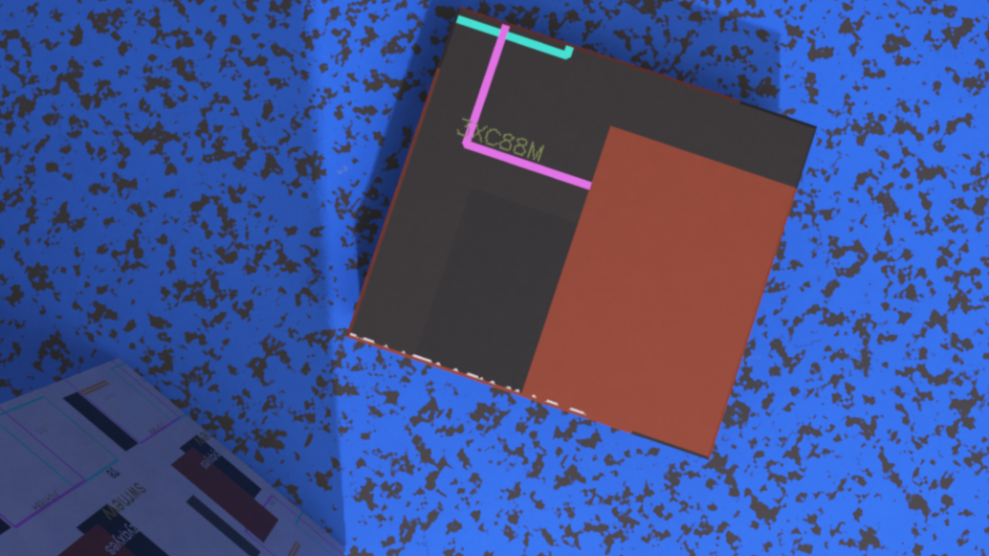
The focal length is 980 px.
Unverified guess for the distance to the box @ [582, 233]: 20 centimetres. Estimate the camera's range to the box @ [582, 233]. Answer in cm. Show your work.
True size ≈ 8.0 cm
Edge pixels: (402, 172), (762, 293)
Size in the image = √((762 - 402)² + (293 - 172)²) = 380 px
Depth = focal length · true size / size in the image = 980 · 8.0 / 380 = 20.6 cm
